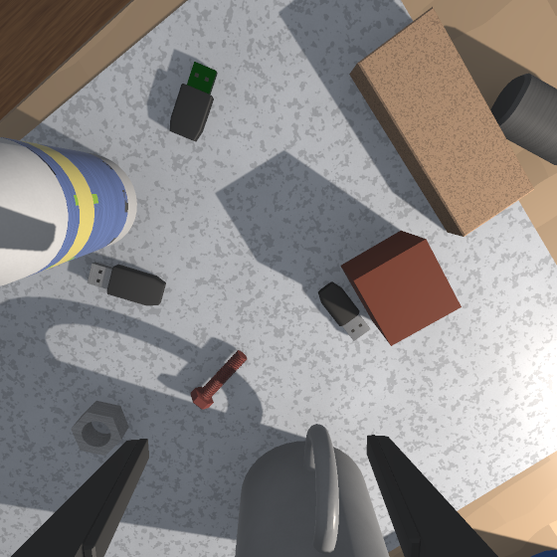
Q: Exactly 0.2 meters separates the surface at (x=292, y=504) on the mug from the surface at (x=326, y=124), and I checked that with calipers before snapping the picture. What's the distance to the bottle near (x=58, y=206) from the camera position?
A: 0.146 meters
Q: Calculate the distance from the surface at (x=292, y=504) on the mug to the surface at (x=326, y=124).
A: 0.2 meters
